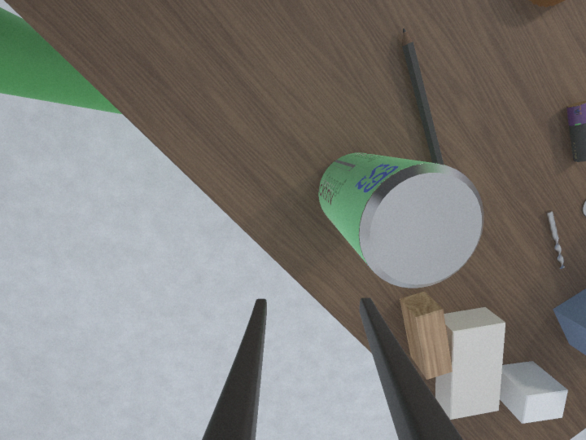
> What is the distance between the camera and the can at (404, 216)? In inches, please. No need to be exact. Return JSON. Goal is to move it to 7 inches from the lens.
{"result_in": 6}
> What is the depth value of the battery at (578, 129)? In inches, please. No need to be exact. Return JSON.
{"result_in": 10}
